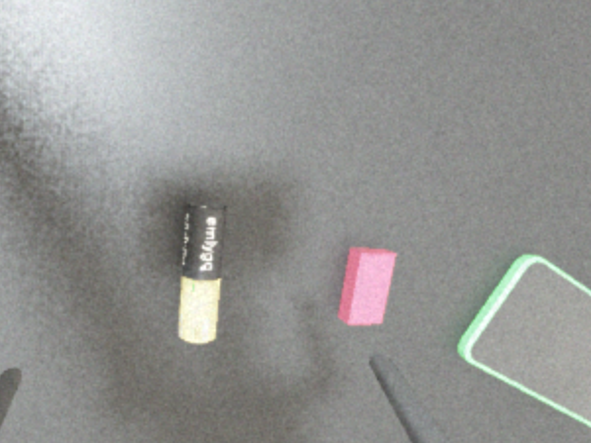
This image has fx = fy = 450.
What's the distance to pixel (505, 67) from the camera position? About 268 mm.
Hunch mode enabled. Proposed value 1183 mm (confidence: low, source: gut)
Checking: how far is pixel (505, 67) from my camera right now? About 268 mm.
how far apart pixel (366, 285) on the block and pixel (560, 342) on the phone About 149 mm.
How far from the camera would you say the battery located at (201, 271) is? About 200 mm.
